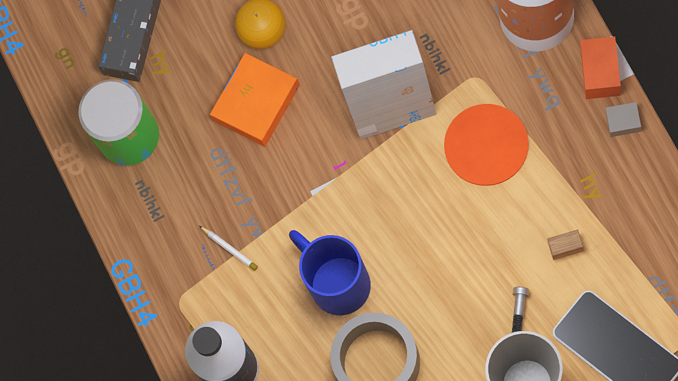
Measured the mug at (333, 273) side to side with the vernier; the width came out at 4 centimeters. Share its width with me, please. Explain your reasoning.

Actual size = 4.0 cm (as stated)
Answer: 4.0 cm
